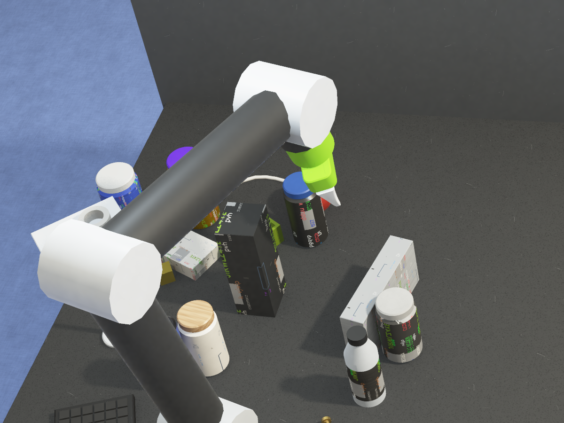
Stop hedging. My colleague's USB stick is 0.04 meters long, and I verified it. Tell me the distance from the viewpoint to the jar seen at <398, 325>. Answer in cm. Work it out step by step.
True size ~ 12.5 cm
Edges: (392, 287), (404, 362)
Size in the image = sqrt((404 - 392)**2 + (362 - 287)**2) = 76 px
Focal length ~ 1410 px
Distance = focal length * true size / size in the image = 1410 * 12.5 / 76 = 231.9 cm
